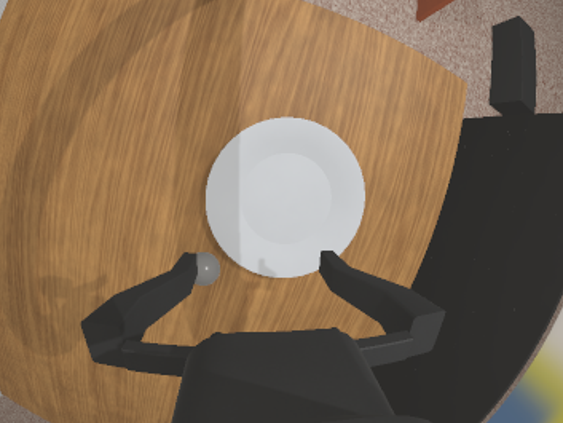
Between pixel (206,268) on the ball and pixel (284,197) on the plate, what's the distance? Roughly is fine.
I get 7 in.
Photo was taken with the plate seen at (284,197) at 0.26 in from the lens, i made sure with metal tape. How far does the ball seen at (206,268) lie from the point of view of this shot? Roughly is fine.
16 in, roughly.
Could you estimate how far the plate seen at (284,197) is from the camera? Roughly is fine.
About 18 in, going by the photo. Is 0.26 in a typo?
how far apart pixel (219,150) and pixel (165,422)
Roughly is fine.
It's about 28 in.
